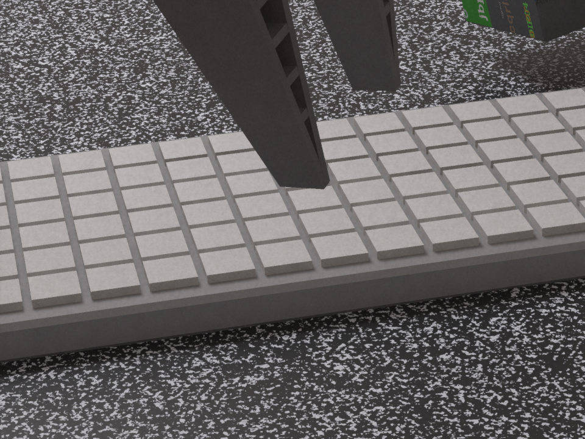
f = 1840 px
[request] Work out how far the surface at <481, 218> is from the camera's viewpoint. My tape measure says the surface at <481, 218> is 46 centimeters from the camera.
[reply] 46 centimeters.
